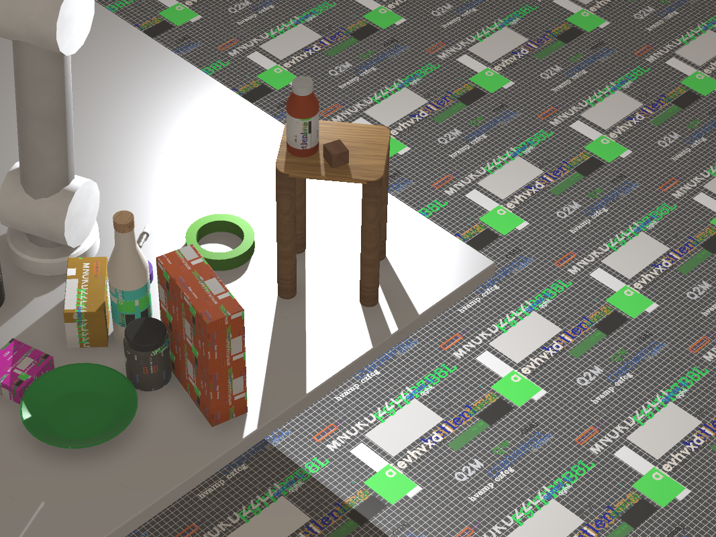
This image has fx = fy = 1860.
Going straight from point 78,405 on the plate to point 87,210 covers 0.35 m.
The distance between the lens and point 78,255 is 2.88 m.
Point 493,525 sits 3.4 m from the camera.
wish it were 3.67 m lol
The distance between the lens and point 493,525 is 3.4 m.
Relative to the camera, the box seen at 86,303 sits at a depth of 2.74 m.
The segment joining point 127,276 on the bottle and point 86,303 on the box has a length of 0.1 m.
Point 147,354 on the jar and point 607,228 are 1.61 m apart.
